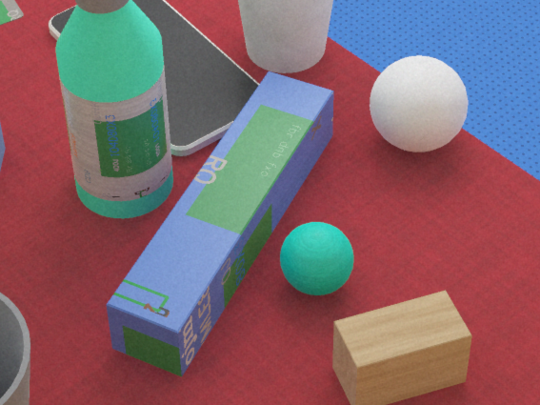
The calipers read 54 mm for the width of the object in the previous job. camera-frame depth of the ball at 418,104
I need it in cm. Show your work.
Actual size ≈ 5.5 cm
Opposite edges: (384, 70), (452, 137)
Size in the image = √((452 − 384)² + (137 − 70)²) = 95 px
Focal length ≈ 1440 px
Distance = focal length × actual size ÷ size in the image = 1440 × 5.5 ÷ 95 = 83.4 cm
